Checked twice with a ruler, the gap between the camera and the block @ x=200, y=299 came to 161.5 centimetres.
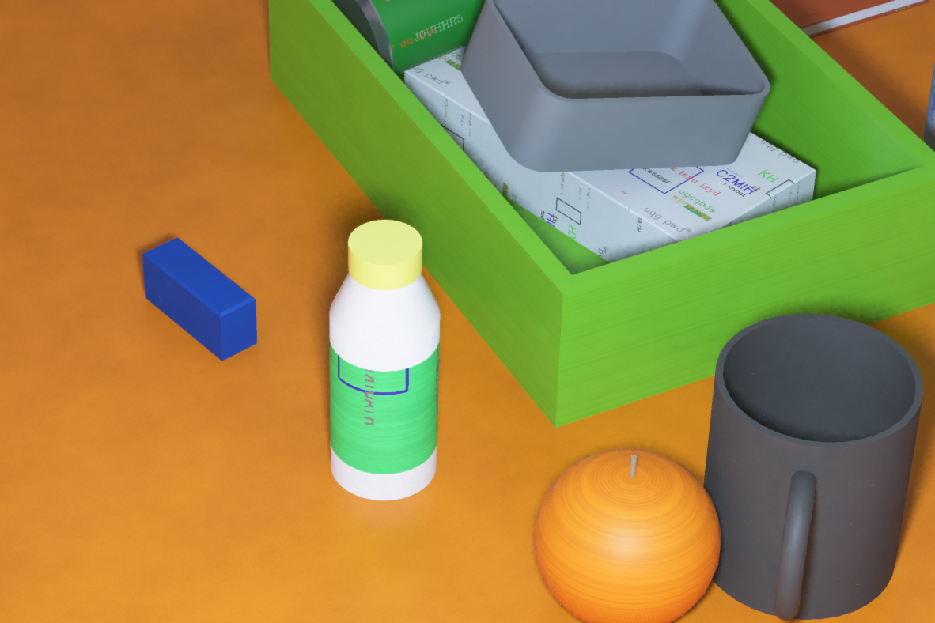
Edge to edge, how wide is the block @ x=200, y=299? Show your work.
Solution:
Depth ≈ 161.5 cm (your figure)
Endpoints: (178, 324), (221, 272)
Size in the image = sqrt((221 - 178)^2 + (324 - 272)^2) = 67 px
Focal length ≈ 2860 px
Actual size = depth * size in the image / focal length = 161.5 * 67 / 2860 = 3.8 cm
